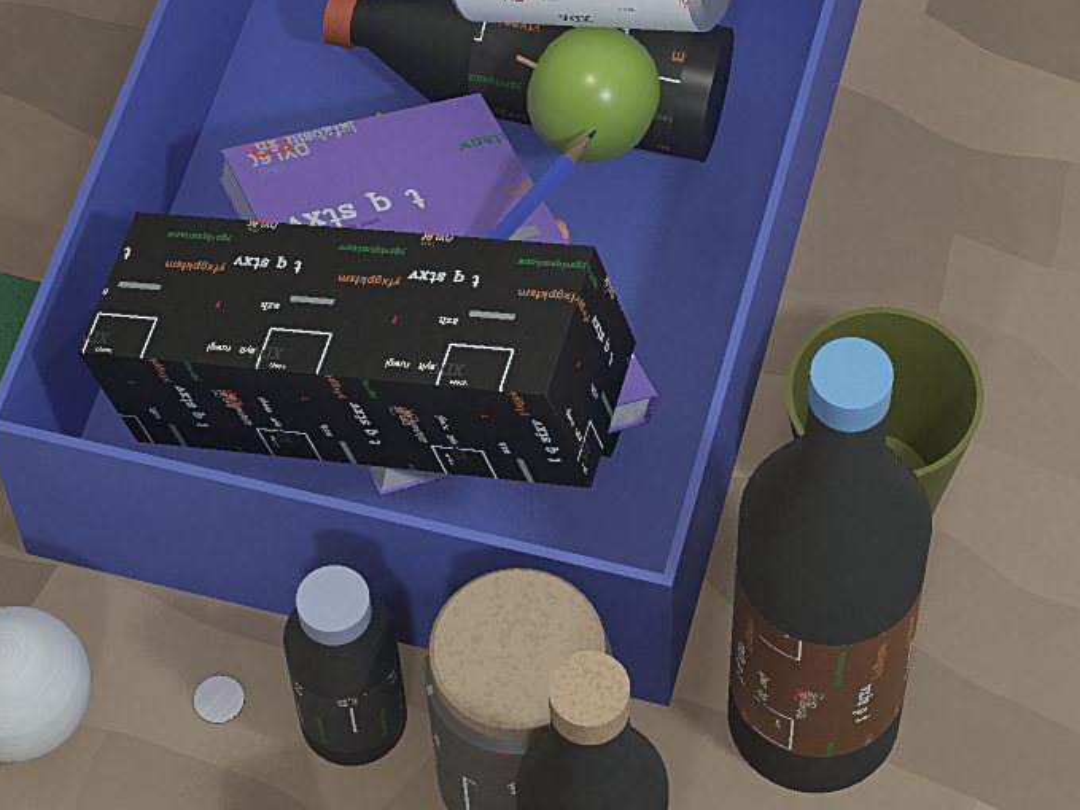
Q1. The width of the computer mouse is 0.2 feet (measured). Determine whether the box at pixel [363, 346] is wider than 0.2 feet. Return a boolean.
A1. true

